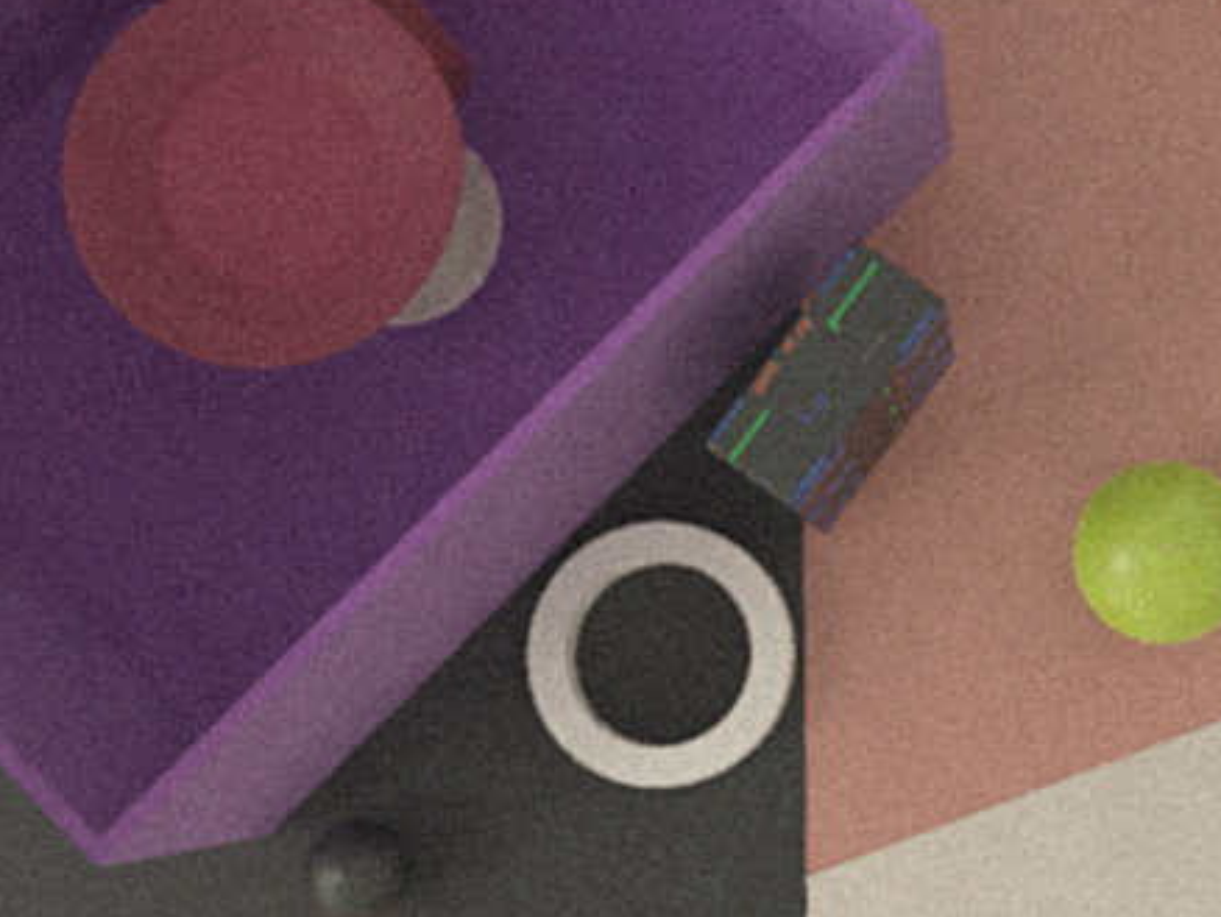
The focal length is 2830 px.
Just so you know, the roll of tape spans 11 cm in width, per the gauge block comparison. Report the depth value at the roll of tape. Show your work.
True size ≈ 11.0 cm (given)
Edges: (531, 655), (793, 655)
Apparent size = 793 - 531 = 262 px
Depth = focal length * true size / apparent size = 2830 * 11.0 / 262 = 118.8 cm
